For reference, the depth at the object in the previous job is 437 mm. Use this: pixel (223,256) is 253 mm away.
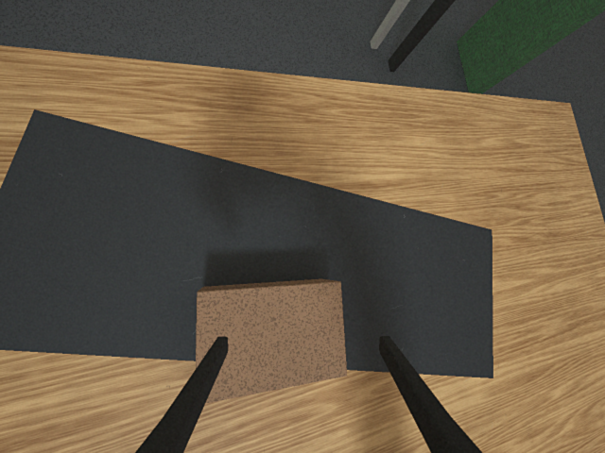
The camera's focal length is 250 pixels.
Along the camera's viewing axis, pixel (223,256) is 253 mm out.
